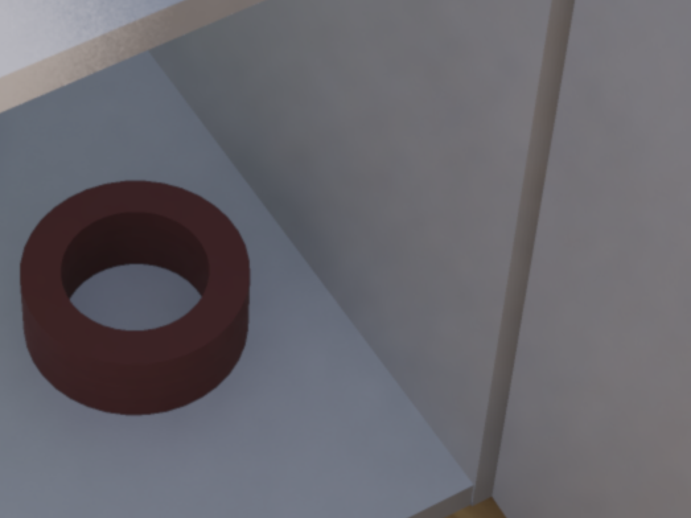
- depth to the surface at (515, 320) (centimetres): 54.5
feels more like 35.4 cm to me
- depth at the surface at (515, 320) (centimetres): 54.5
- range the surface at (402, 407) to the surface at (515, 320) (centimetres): 6.2
